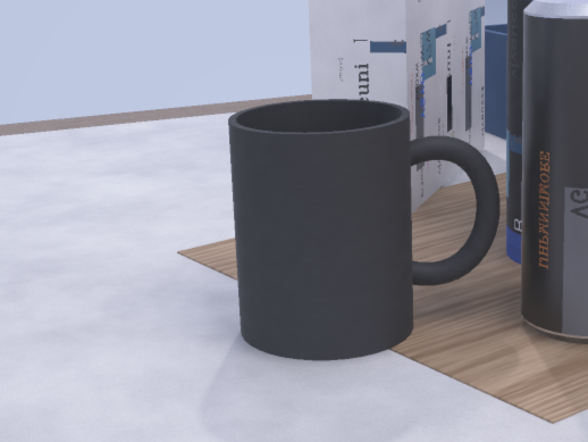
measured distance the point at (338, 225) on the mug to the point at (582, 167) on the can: 0.09 m
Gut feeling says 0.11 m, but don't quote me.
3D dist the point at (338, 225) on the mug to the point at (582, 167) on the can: 0.09 m
